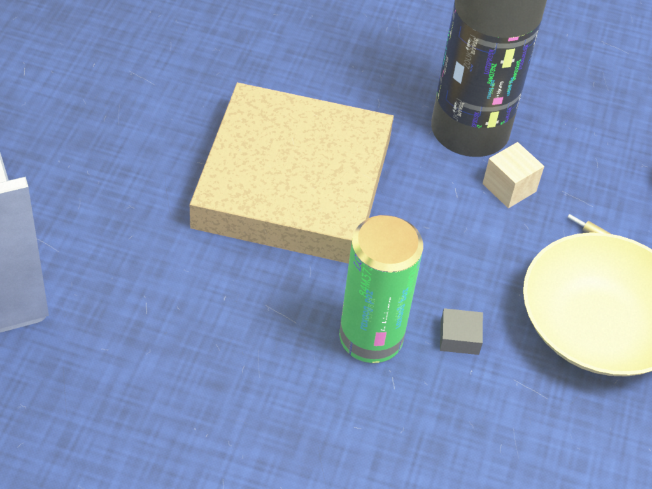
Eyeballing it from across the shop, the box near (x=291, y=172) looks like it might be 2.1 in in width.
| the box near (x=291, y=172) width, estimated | 5.9 in. |
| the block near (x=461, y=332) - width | 1.3 in. |
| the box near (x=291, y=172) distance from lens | 42.5 in. |
